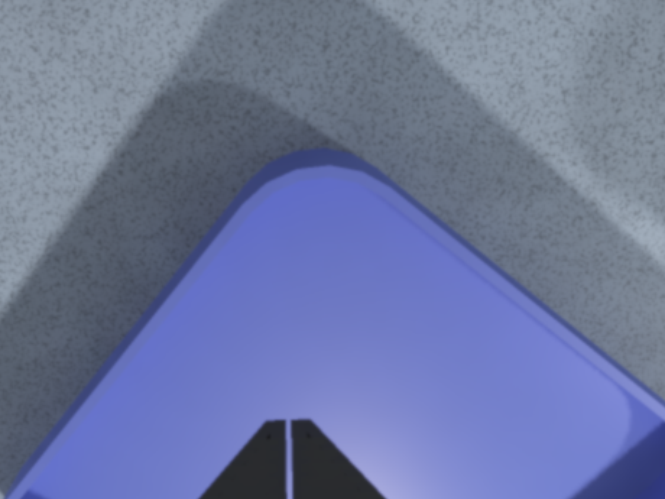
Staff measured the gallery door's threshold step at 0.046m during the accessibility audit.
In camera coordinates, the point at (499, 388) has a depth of 0.25m.
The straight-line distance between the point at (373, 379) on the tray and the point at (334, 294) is 0.05m.
